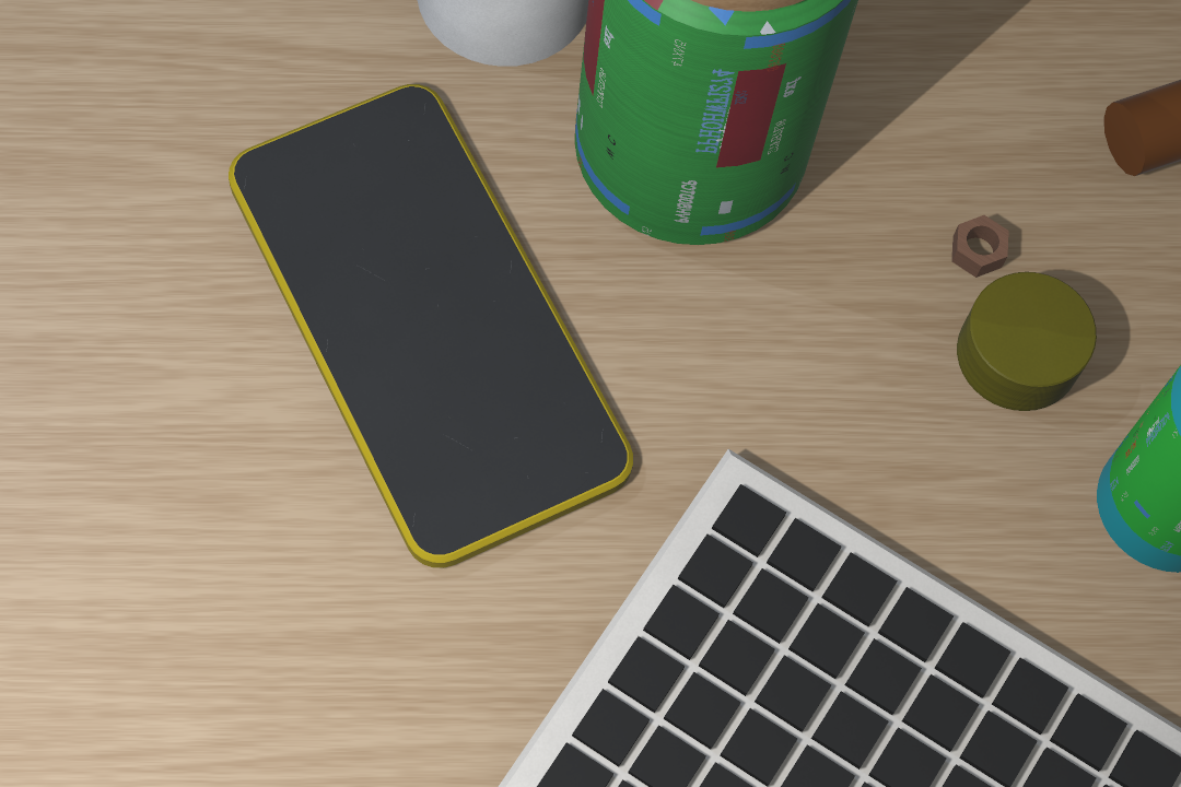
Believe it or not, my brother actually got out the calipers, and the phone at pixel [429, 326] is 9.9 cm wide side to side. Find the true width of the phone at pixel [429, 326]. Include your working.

True span = 9.9 cm, as given
So the width is 9.9 cm.
